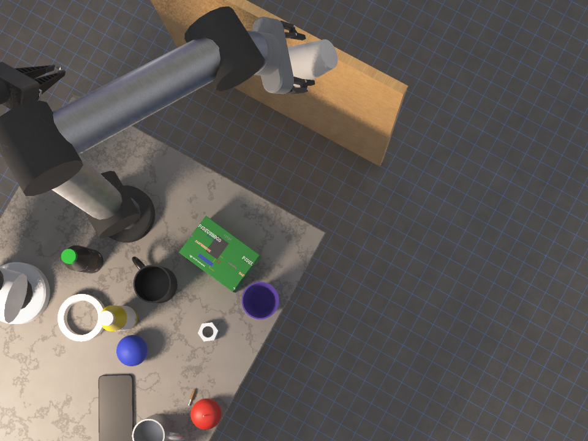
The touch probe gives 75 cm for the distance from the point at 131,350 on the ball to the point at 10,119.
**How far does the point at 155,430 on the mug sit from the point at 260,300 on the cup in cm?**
Approx. 36 cm

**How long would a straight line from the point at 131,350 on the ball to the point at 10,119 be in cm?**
75 cm

